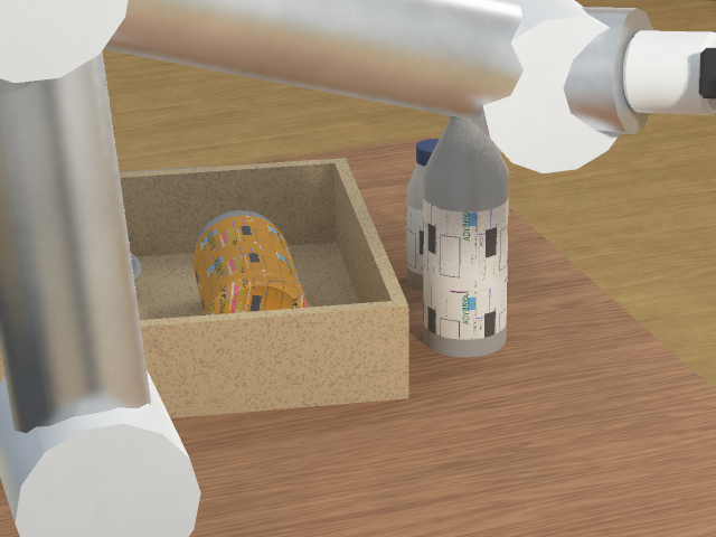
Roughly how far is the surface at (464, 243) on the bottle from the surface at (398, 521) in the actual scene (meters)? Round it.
0.3 metres
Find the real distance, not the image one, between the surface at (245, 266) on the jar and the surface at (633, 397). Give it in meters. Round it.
0.3 metres
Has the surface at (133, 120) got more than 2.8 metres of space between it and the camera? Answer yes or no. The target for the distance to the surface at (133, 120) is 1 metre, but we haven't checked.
yes
